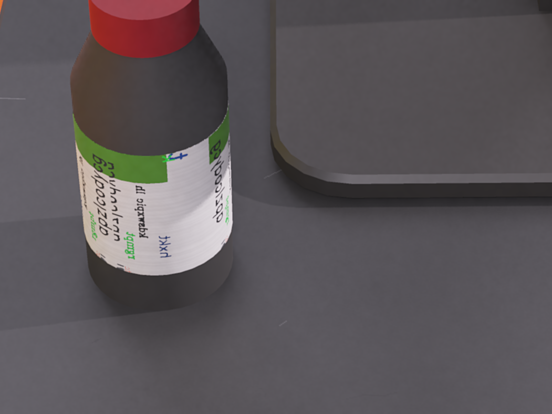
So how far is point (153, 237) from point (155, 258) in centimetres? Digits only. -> 0.9
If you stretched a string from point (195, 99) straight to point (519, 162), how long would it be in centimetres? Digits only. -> 12.6
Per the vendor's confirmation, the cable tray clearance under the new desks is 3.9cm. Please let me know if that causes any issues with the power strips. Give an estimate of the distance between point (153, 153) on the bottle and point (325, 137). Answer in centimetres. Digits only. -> 9.7
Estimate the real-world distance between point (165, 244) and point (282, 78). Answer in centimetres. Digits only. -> 10.2
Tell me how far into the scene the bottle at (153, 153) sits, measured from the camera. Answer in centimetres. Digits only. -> 58
